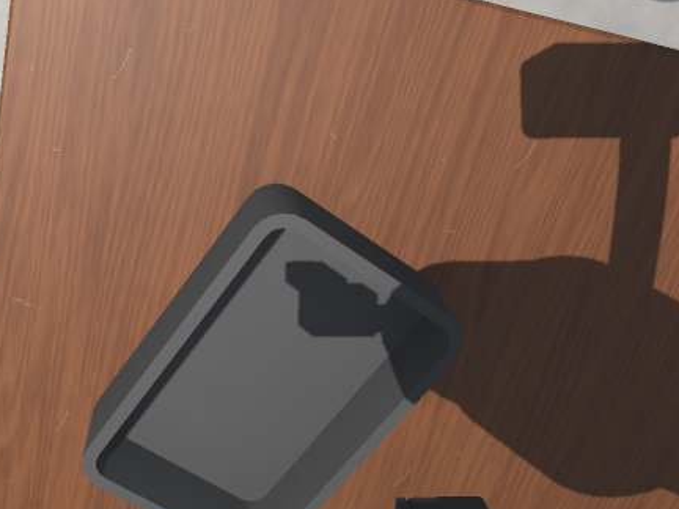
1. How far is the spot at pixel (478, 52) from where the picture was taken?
41.4 cm.
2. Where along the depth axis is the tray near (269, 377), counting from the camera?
46.6 cm.
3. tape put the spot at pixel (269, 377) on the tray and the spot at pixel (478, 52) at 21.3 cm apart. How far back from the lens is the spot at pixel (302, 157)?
42.1 cm.
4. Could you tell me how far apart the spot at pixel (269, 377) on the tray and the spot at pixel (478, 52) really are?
21.3 cm.
